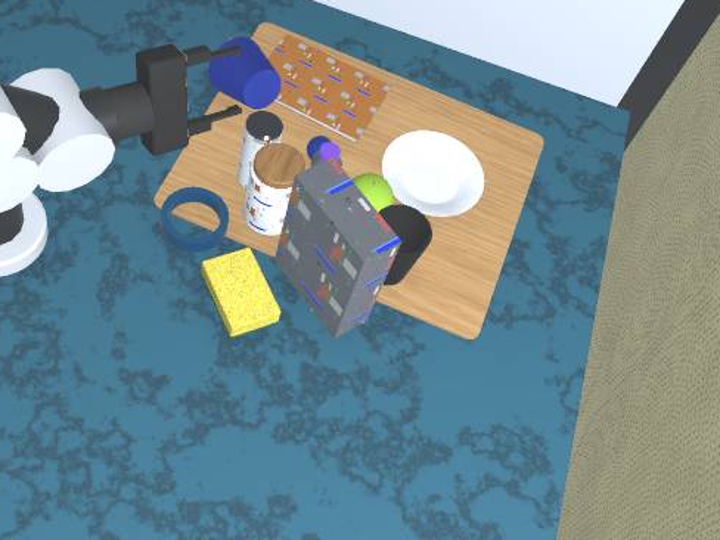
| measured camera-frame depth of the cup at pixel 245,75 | 141 centimeters |
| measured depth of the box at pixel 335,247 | 130 centimeters |
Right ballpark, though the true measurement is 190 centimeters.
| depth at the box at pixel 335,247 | 190 centimeters |
